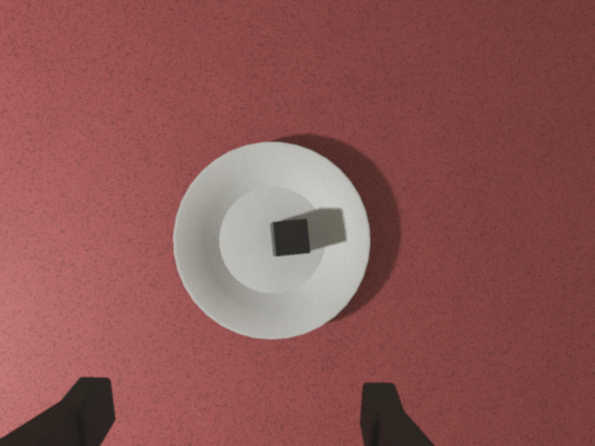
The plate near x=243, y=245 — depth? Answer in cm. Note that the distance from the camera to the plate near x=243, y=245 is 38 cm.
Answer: 38 cm, as you mentioned.
